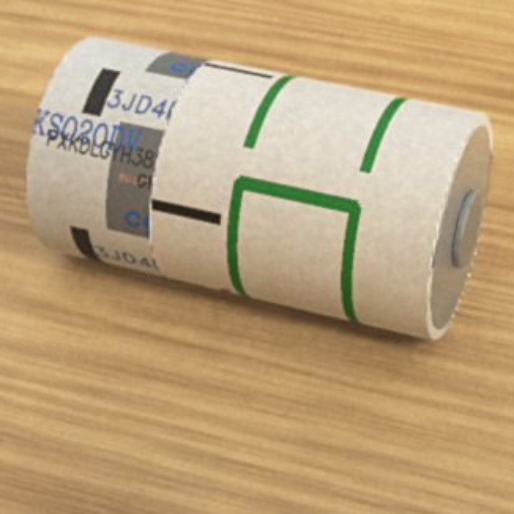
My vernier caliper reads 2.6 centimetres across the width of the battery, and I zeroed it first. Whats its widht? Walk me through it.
True size ≈ 2.6 cm (as stated)
There's nothing to calculate: the width is 2.6 cm.
